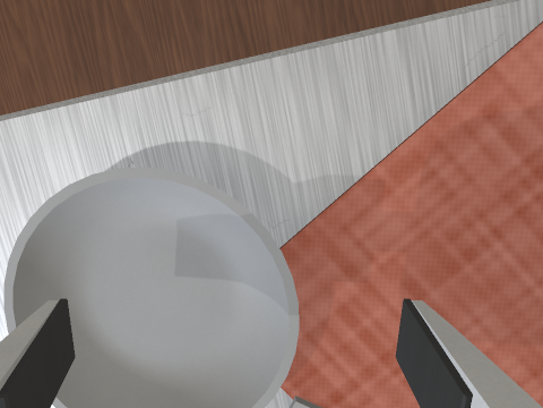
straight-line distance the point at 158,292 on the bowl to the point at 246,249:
0.03 metres
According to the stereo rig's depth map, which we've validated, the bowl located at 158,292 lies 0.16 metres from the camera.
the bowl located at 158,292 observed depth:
0.16 metres
